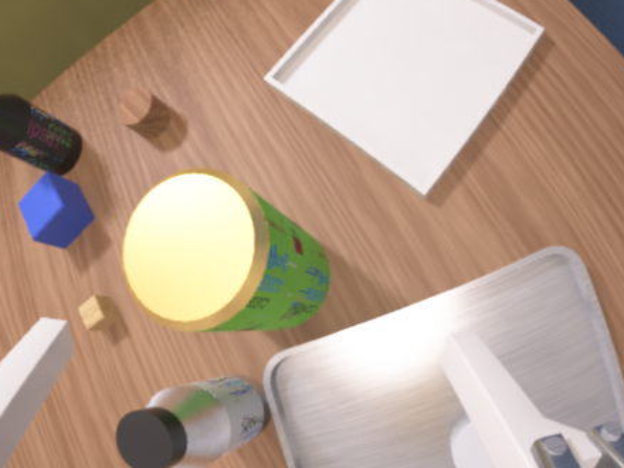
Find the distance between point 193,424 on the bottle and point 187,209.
My estimate is 9.9 cm.
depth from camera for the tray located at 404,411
I'd estimate 24.8 cm.
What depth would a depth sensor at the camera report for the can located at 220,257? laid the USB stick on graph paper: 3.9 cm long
16.4 cm.
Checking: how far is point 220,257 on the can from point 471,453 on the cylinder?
I get 16.5 cm.
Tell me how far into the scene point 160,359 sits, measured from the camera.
I'd say 29.3 cm.
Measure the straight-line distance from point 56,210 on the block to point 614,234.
Estimated: 37.8 cm.
